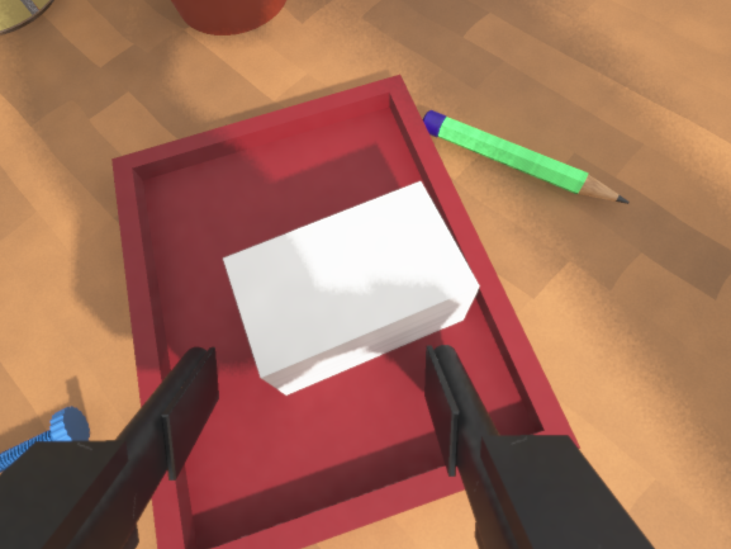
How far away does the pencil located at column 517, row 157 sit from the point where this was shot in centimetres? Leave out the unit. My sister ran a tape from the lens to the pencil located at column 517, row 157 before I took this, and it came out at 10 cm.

10

